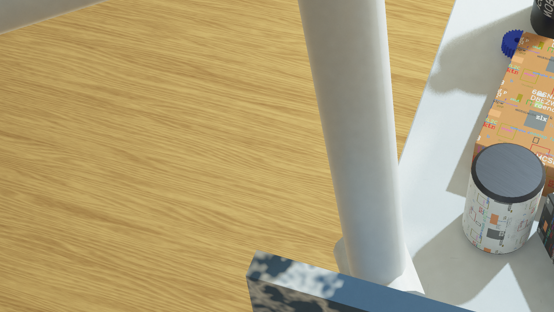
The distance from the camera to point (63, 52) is 211.4 cm.
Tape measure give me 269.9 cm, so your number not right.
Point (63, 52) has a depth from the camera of 269.9 cm.
